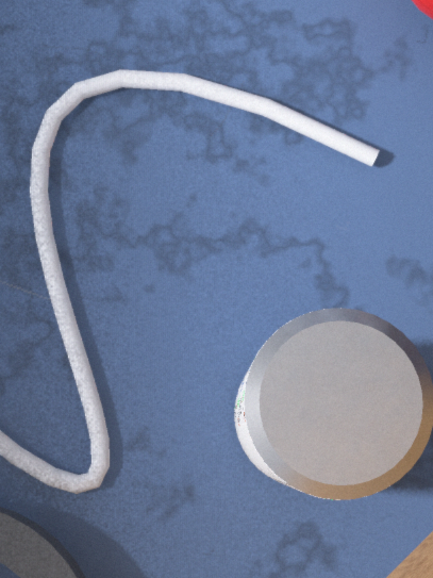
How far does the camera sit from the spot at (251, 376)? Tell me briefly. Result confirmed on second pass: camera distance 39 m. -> That 39 m doesn't fit this picture. I'd estimate 39.2cm.
